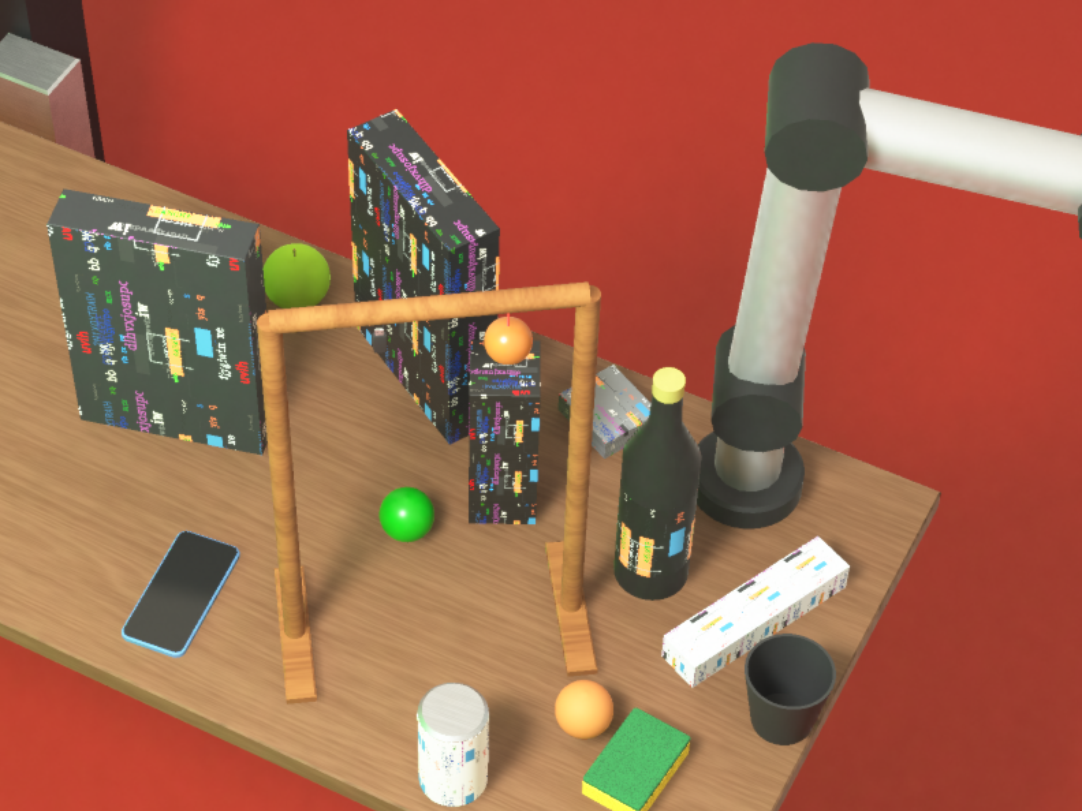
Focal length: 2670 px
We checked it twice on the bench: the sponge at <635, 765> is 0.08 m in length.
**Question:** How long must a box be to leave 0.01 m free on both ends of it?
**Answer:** 0.1 m

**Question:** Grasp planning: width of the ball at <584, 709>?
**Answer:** 0.04 m

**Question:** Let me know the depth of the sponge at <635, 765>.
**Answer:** 2 m

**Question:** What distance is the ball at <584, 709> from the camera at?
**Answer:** 2.01 m

